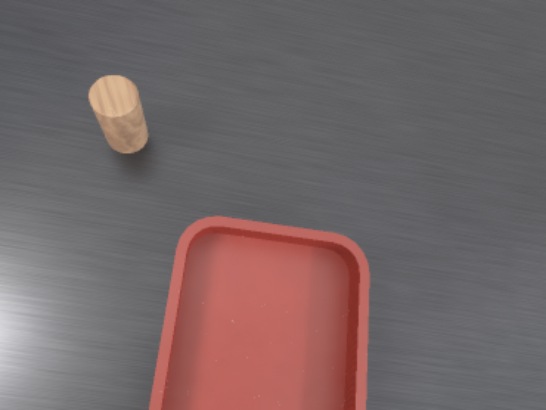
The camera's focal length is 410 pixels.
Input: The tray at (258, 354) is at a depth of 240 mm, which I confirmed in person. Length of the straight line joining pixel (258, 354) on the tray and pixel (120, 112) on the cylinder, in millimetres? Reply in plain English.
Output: I get 161 mm.
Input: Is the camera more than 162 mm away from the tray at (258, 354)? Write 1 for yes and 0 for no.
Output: 1
